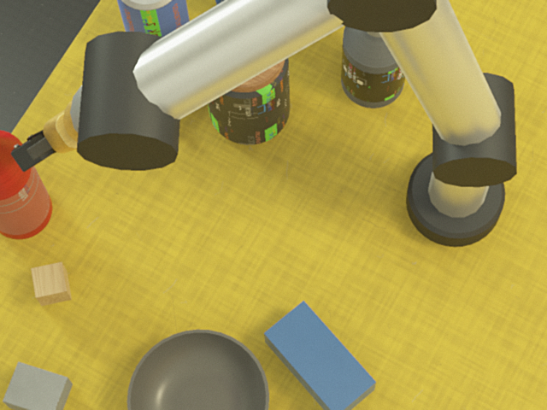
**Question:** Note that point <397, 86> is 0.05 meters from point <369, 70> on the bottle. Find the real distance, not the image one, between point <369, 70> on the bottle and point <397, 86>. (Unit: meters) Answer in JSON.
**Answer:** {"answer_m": 0.05}

